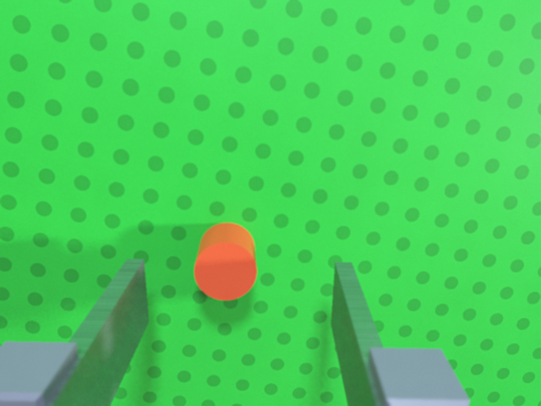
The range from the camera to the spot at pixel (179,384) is 19 cm.
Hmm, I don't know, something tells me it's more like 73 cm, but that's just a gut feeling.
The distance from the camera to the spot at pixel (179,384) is 19 cm.
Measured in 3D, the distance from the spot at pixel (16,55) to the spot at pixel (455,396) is 16 cm.
